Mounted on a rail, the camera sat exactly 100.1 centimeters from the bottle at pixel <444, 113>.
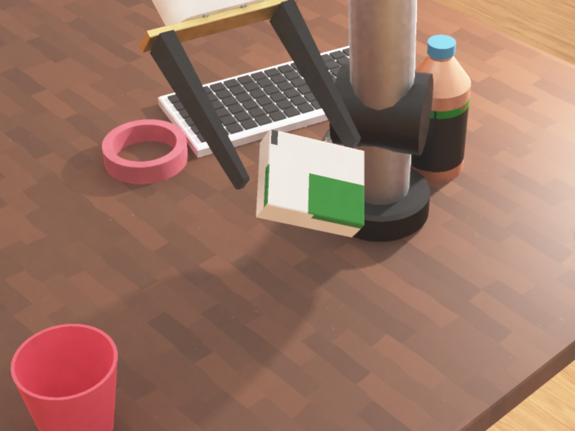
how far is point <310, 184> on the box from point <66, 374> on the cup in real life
approximately 27.6 centimeters
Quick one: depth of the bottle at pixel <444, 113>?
100.1 centimeters
